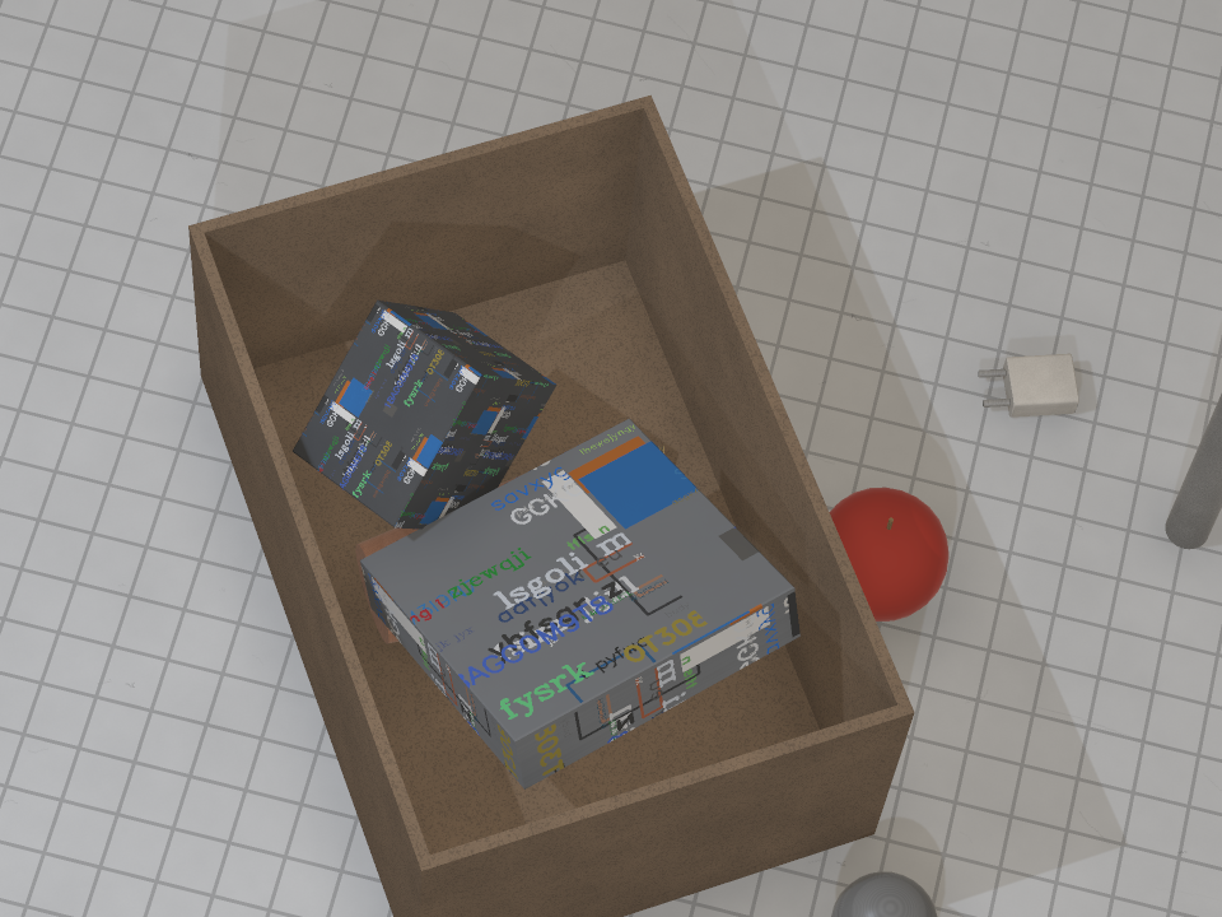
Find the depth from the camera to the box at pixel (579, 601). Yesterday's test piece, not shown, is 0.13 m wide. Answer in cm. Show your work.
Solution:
Physical size ≈ 17.3 cm
Edges: (433, 680), (726, 517)
Size in the image = √((726 − 433)² + (680 − 517)²) = 335 px
Focal length ≈ 3850 px
Distance = focal length × physical size / size in the image = 3850 × 17.3 / 335 = 198.8 cm
